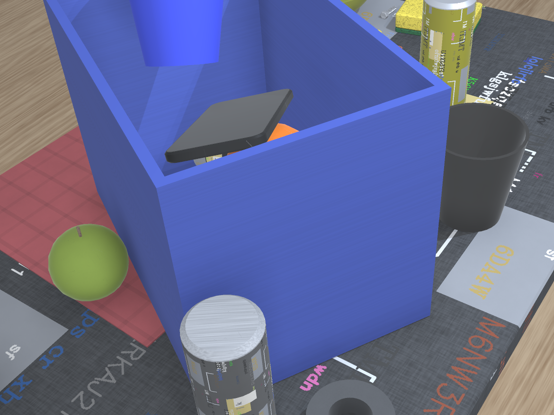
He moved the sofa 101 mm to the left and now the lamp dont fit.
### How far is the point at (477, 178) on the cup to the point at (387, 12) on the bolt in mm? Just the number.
436

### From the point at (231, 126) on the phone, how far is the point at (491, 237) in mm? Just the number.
280

